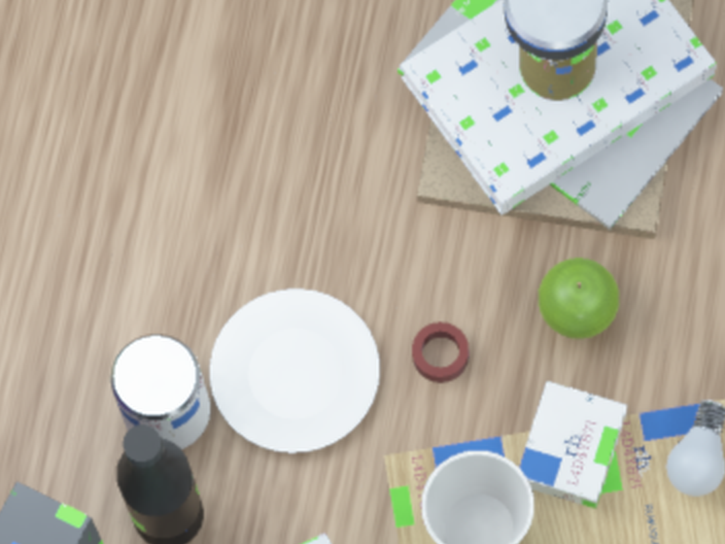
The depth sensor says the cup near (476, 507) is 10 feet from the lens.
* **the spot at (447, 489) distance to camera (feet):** 10
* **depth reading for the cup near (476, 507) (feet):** 10
